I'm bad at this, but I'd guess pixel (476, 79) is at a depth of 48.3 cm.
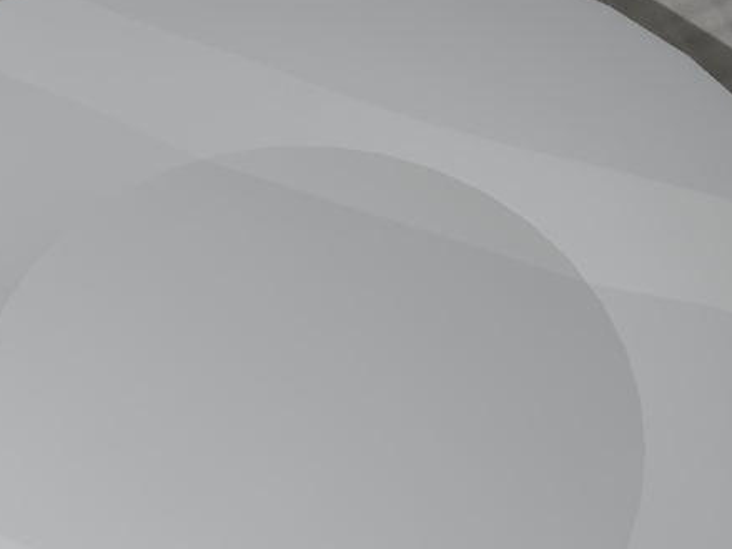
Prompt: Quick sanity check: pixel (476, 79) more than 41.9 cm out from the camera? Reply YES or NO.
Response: YES

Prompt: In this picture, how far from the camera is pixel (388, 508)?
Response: 49.7 cm

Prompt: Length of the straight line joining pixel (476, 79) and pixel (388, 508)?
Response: 10.2 cm

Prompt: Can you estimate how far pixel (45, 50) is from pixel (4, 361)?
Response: 7.3 cm

